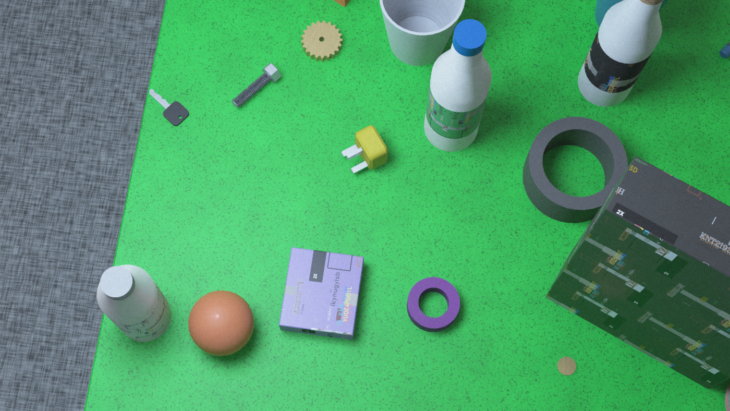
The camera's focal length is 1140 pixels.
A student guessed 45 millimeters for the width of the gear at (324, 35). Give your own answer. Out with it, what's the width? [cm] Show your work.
Depth ~ 128.9 cm
Opposite edges: (301, 43), (342, 39)
Span in the image = sqrt((342 - 301)**2 + (43 - 39)**2) = 41 px
True span = depth * span in the image / focal length = 128.9 * 41 / 1140 = 4.6 cm
